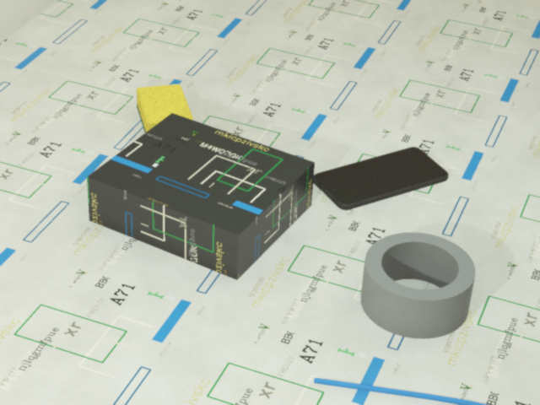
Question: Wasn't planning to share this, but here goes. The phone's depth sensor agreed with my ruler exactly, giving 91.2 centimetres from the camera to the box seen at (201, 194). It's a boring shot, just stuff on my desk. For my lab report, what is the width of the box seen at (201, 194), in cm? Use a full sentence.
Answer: For the box seen at (201, 194), the width is 15.2 centimetres.

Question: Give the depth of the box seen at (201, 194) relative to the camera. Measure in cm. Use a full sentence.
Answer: Seen from the camera, the box seen at (201, 194) lies at a depth of 91.2 centimetres.

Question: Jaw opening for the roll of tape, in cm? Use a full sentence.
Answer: In reality, the roll of tape is 7.9 centimetres wide.

